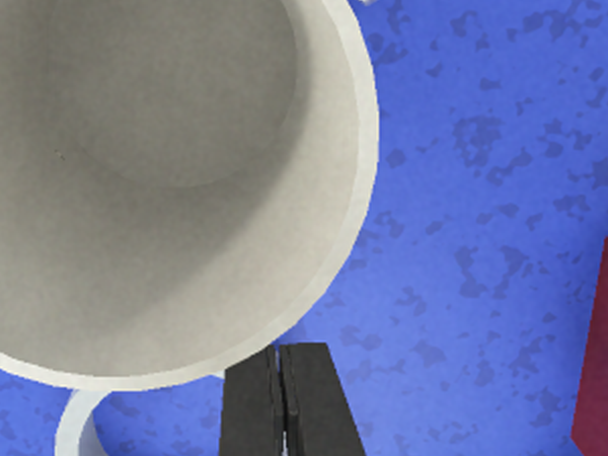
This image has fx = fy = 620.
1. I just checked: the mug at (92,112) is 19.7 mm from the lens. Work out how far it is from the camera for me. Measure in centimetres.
About 19.7cm, going by the photo. Is 19.7 mm a typo?
